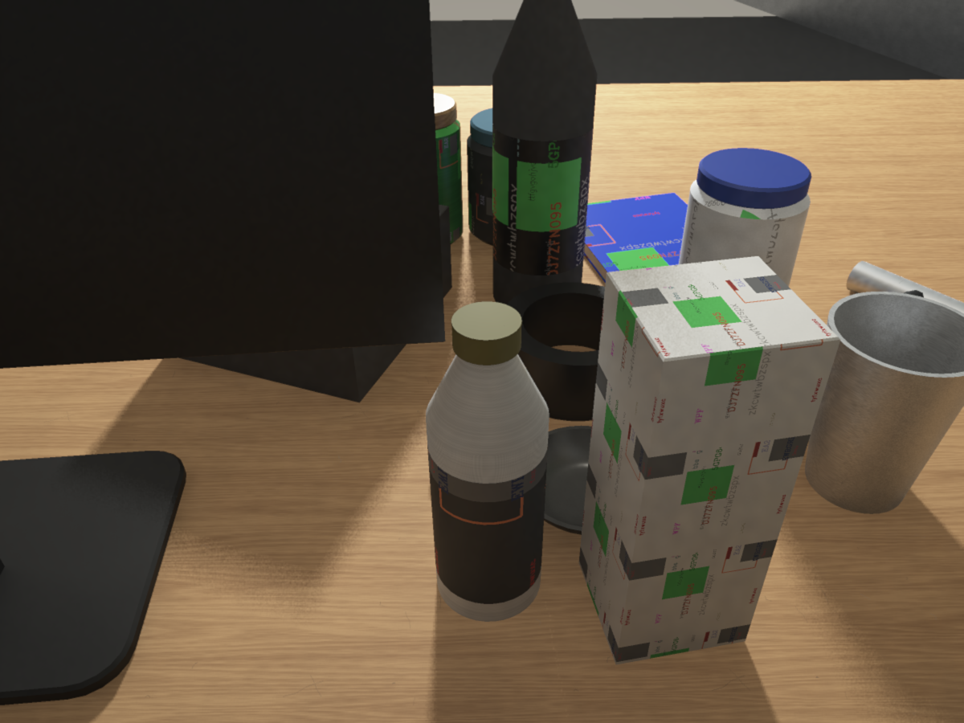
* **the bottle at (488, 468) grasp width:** 0.055 m
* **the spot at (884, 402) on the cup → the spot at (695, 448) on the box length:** 0.166 m
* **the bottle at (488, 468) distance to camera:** 0.347 m
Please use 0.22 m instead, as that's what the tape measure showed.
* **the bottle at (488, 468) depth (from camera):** 0.22 m
